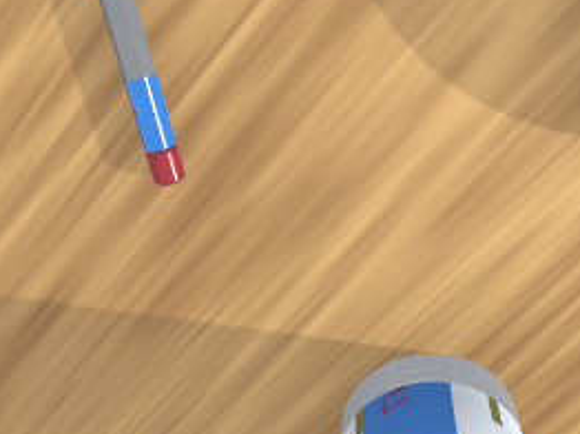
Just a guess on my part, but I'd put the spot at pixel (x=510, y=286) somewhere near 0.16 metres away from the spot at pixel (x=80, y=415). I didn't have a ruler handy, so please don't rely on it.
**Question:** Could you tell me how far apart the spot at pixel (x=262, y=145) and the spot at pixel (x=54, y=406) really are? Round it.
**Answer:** About 0.11 metres

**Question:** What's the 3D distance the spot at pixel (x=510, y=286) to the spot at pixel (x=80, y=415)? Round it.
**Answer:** About 0.14 metres

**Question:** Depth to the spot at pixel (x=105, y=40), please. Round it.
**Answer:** About 0.21 metres

